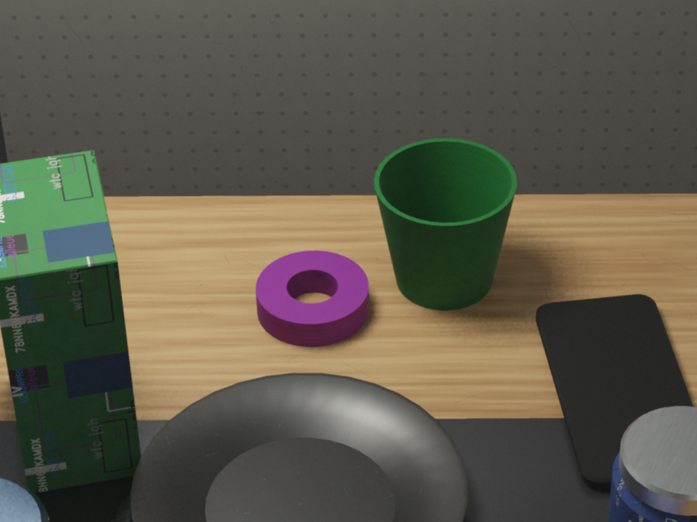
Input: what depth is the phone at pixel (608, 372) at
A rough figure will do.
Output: The camera sees the phone at pixel (608, 372) at a depth of 125 cm.
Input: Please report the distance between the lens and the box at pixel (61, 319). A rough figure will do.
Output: Seen from the camera, the box at pixel (61, 319) lies at a depth of 112 cm.
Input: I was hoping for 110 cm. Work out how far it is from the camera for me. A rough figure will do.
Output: The distance between the lens and the box at pixel (61, 319) is 112 cm.
